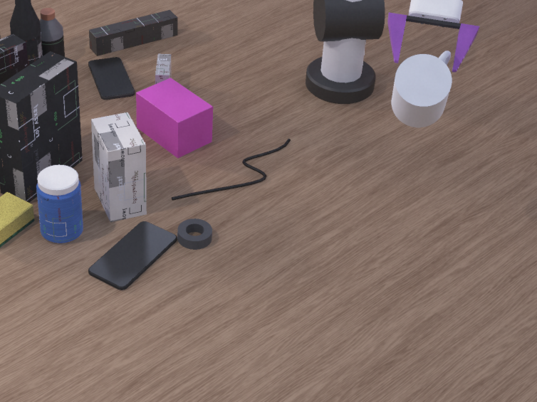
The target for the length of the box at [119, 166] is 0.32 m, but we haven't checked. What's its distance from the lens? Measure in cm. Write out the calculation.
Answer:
Actual span ≈ 18.5 cm
Opposite edges: (117, 114), (122, 219)
Span in the image = √((122 - 117)² + (219 - 114)²) = 105 px
Focal length ≈ 1080 px
Distance from the camera = focal length · actual span / span in the image = 1080 · 18.5 / 105 = 190.3 cm
